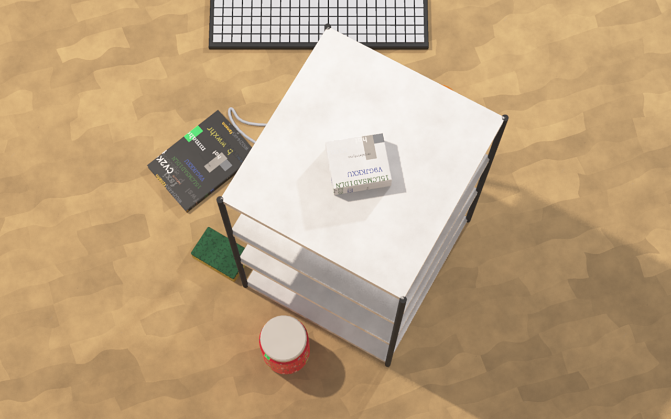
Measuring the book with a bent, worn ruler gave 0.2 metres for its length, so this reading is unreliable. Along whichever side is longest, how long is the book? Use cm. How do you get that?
Depth ≈ 230.2 cm
Opposite edges: (167, 189), (238, 132)
Span in pixels = sqrt((238 - 167)^2 + (189 - 132)^2) = 91 px
Focal length ≈ 1210 px
Real span = depth * span in pixels / focal length = 230.2 * 91 / 1210 = 17.3 cm
